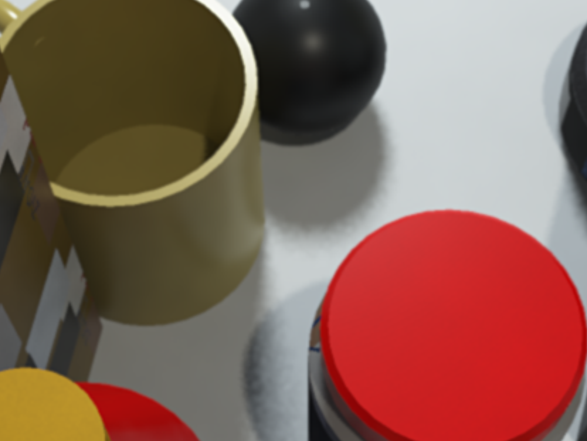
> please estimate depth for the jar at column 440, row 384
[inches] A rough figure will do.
12
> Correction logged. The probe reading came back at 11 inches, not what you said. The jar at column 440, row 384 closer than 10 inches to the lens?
No.
